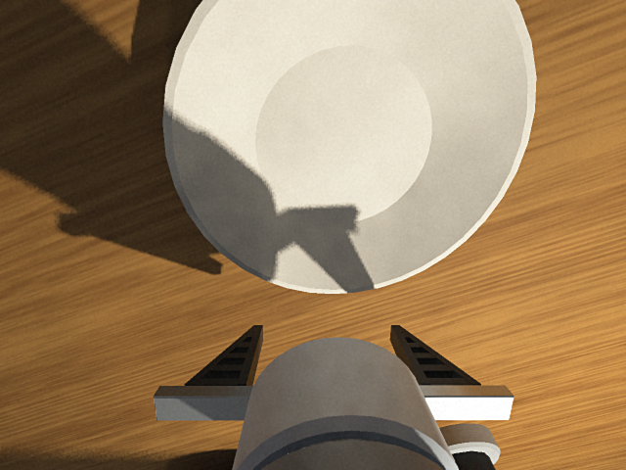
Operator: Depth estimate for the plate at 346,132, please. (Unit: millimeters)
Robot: 135 millimeters from the camera.
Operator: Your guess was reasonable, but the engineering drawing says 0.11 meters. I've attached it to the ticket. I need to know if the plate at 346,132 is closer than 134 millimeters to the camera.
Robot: Yep
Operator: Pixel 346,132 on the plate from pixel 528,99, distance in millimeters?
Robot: It comes to 56 millimeters.
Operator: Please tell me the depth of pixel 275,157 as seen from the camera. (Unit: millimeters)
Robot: 113 millimeters.
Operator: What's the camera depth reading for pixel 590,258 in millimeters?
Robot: Depth: 160 millimeters.
